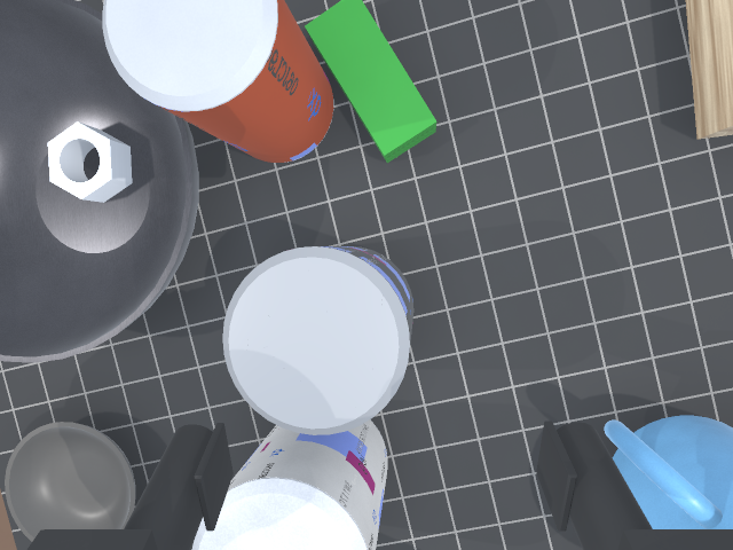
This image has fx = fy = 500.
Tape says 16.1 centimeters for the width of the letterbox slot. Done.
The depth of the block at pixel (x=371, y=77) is 26.4 centimeters.
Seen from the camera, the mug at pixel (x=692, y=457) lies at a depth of 23.7 centimeters.
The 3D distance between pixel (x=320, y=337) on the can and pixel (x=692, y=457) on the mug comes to 19.1 centimeters.
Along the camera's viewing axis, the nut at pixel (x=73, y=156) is 29.7 centimeters out.
